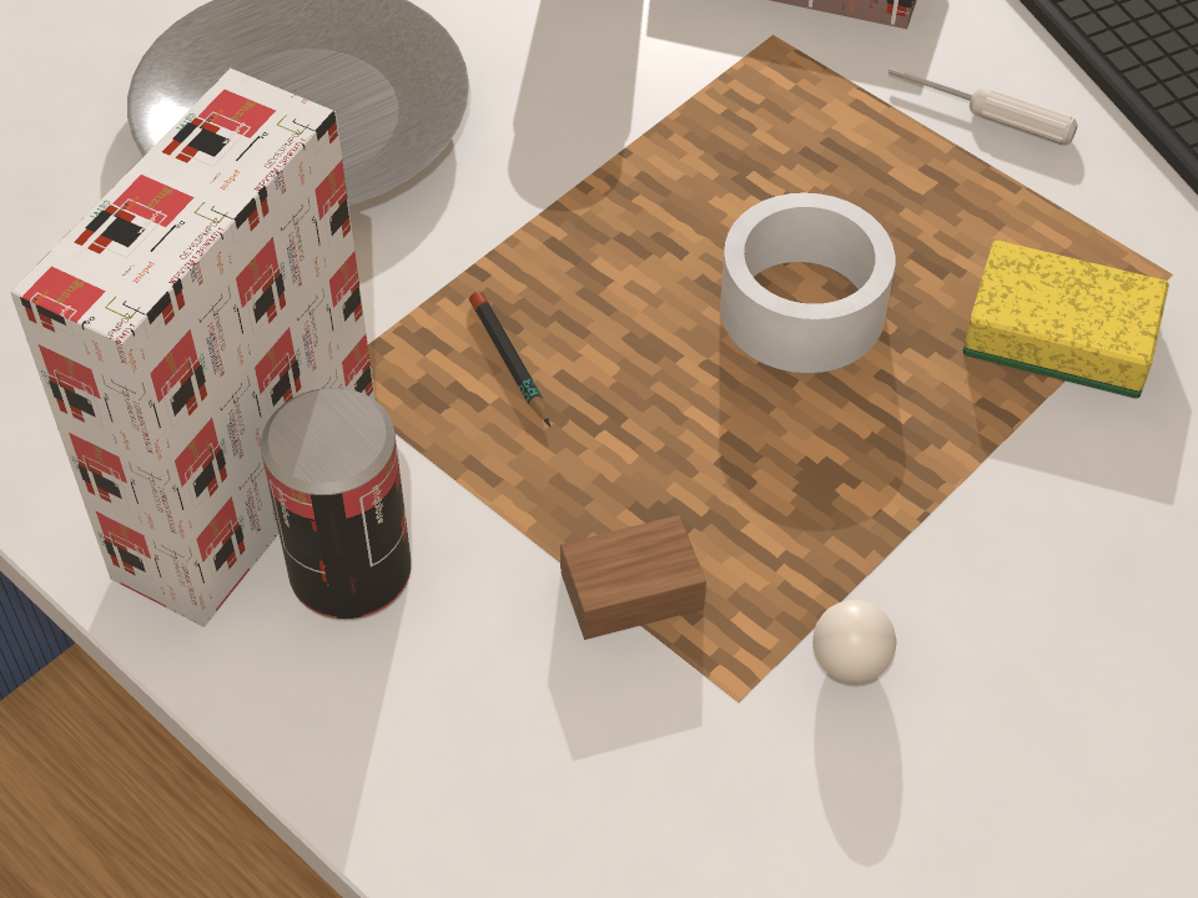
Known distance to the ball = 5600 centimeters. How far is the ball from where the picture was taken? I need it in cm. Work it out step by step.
5600 centimeters can't be right, so I'll go by the picture.
Real span: about 4.2 cm
Edges: (813, 641), (895, 641)
Span in the image = 895 - 813 = 82 px
Focal length: about 1990 px
Distance = focal length * real span / span in the image = 1990 * 4.2 / 82 = 101.9 cm
